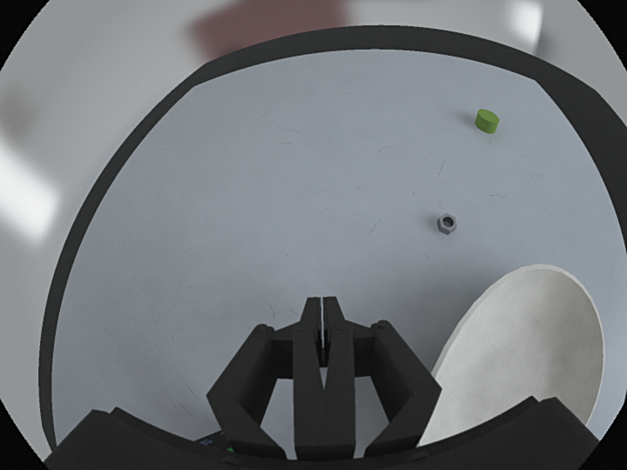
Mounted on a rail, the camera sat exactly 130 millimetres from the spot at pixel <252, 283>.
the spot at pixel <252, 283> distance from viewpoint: 130 millimetres
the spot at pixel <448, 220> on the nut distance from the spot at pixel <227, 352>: 155 millimetres
